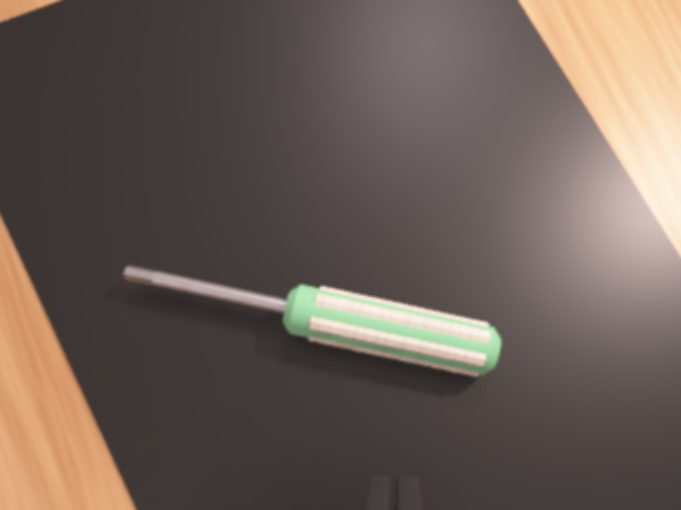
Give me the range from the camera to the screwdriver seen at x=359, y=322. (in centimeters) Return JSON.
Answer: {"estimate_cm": 22.2}
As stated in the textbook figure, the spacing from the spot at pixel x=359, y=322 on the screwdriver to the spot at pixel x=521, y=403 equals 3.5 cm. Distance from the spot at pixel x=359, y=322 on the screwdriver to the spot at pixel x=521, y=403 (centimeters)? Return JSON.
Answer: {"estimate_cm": 3.5}
